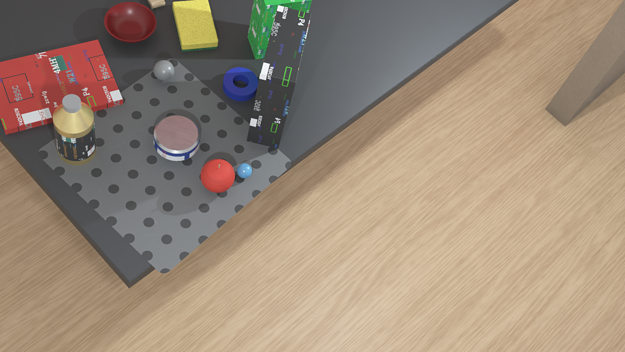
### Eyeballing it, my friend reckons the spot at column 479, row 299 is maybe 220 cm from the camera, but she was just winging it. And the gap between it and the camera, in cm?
236

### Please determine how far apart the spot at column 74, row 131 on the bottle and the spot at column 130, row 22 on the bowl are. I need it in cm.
36

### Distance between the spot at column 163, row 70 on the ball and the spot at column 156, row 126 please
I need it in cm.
13

